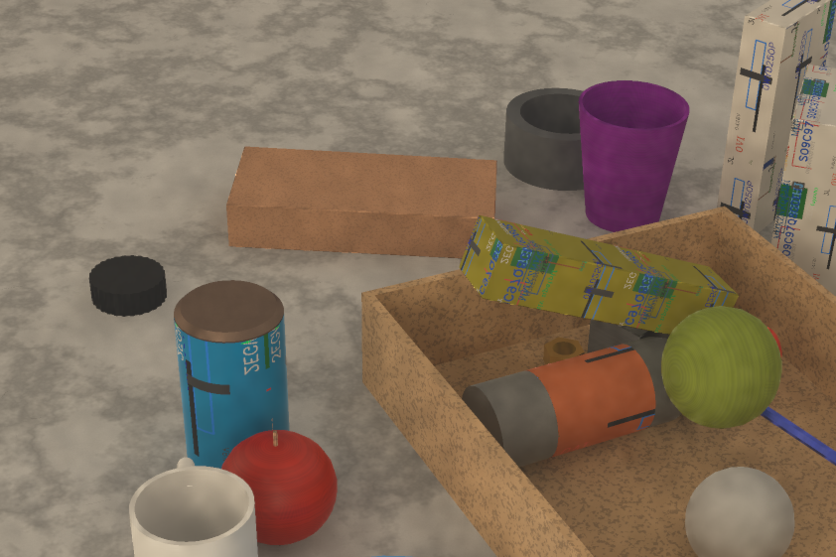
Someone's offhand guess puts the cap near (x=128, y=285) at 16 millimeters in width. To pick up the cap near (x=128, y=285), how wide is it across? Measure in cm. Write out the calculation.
Depth ≈ 115.7 cm
Opposite edges: (90, 285), (166, 285)
Size in the image = 166 - 90 = 76 px
Focal length ≈ 1580 px
Physical size = depth · size in the image / focal length = 115.7 · 76 / 1580 = 5.6 cm
